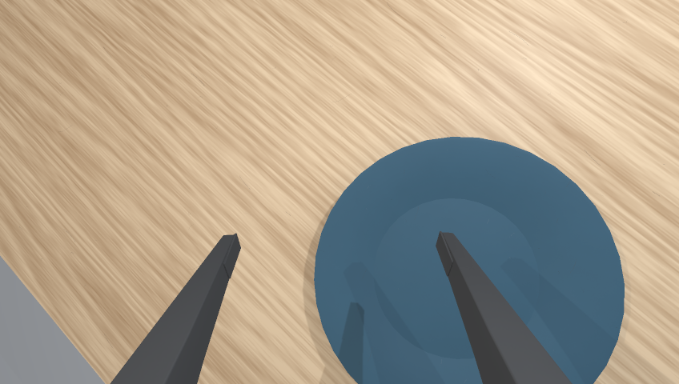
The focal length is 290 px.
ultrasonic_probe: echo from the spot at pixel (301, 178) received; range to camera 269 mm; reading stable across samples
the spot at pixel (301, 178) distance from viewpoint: 269 mm
